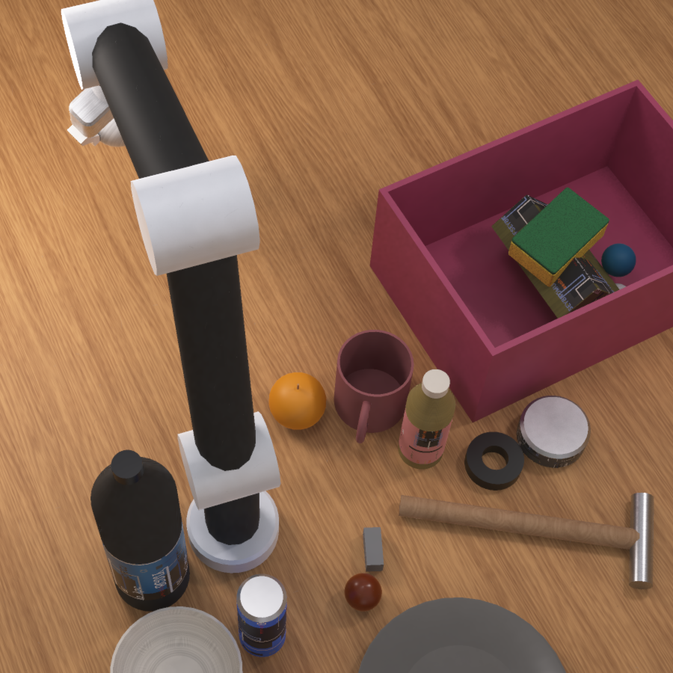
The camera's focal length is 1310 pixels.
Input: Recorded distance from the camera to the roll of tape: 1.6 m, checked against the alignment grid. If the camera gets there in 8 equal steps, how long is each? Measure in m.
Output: 0.2
